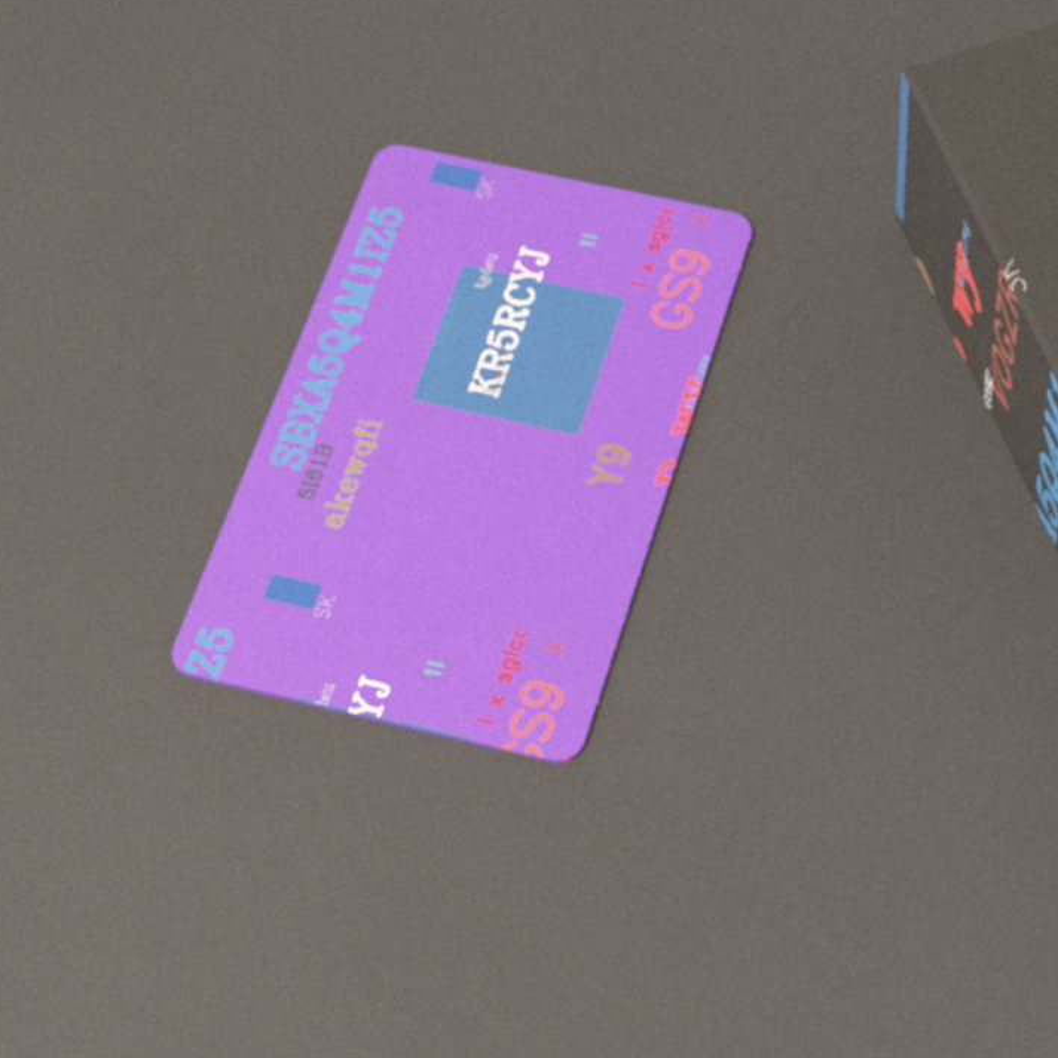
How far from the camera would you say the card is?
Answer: Approx. 407 mm.
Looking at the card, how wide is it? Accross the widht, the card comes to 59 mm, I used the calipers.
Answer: 59 mm.
